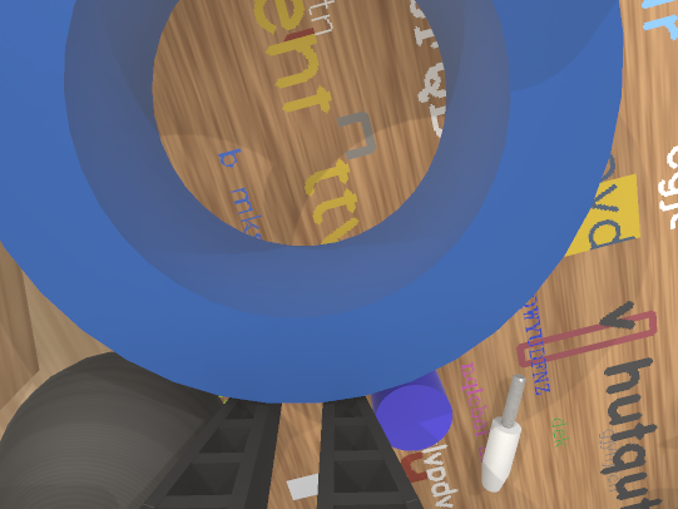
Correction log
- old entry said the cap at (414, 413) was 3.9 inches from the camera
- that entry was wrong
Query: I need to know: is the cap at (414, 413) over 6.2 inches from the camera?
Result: no
